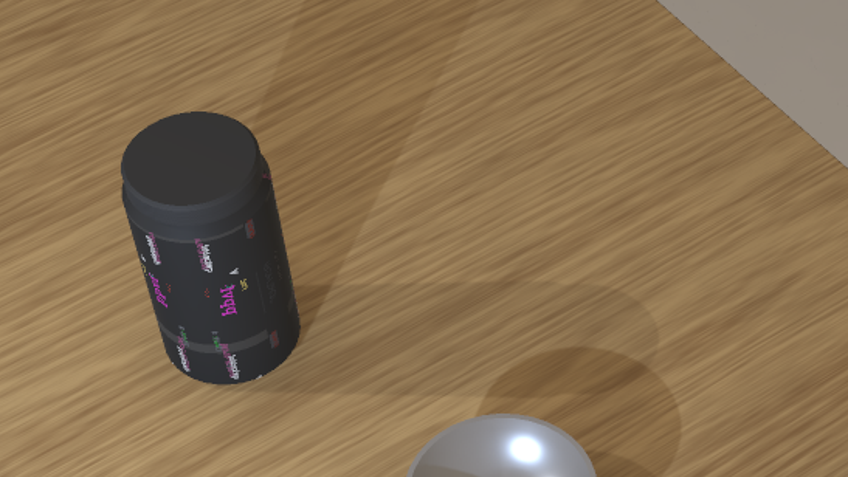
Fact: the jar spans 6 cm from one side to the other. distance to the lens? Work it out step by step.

Physical span = 6.0 cm (given)
Edge pixels: (142, 265), (282, 230)
Span in the image = √((282 − 142)² + (265 − 230)²) = 144 px
Focal length ≈ 2040 px
Distance = focal length × physical span / span in the image = 2040 × 6.0 / 144 = 85.0 cm
